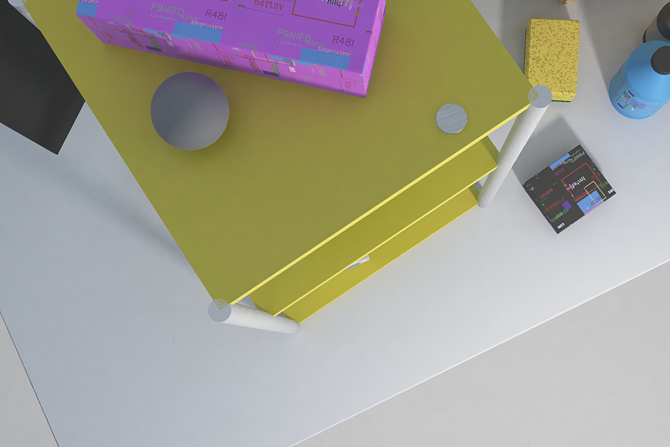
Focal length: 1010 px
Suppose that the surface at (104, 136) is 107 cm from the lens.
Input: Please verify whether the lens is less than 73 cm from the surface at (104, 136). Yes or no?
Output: No
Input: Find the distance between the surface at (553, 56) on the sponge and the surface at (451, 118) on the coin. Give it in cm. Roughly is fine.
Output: 44
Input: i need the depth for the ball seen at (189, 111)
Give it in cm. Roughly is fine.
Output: 58
